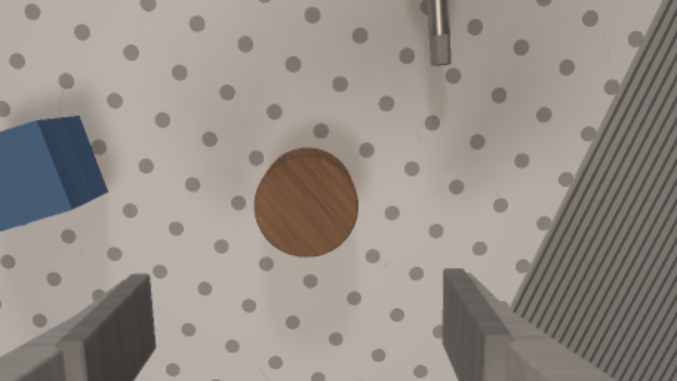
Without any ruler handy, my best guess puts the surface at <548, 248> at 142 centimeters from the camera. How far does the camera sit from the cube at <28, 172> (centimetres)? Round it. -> ~16 centimeters
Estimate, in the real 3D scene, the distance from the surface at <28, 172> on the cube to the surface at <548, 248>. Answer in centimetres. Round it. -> ~113 centimeters
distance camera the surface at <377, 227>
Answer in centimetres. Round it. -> ~20 centimeters
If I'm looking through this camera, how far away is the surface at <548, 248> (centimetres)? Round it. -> ~115 centimeters
